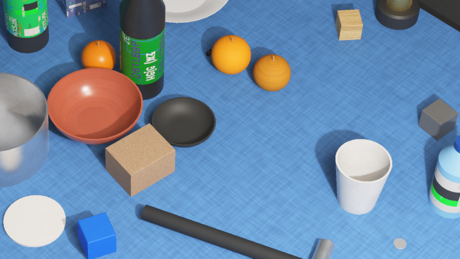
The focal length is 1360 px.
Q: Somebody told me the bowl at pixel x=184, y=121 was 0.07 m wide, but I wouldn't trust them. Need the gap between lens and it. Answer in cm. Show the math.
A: Actual size ≈ 9.7 cm
Opposite edges: (165, 101), (204, 140)
Apparent size = √((204 - 165)² + (140 - 101)²) = 55 px
Distance from the camera = focal length × actual size / apparent size = 1360 × 9.7 / 55 = 239.9 cm
